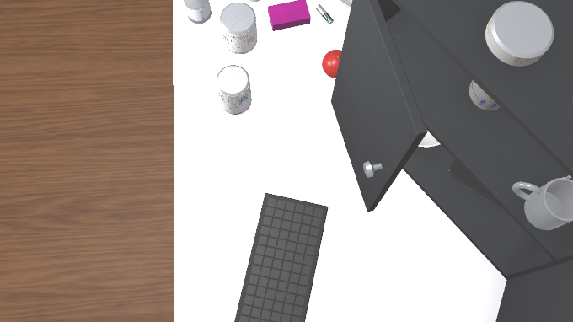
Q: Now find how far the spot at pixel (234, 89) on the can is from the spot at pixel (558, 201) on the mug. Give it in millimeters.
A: 621 mm.
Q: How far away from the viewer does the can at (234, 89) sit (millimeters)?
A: 1339 mm.
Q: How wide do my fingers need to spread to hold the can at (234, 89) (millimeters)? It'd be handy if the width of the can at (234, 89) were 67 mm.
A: 62 mm.
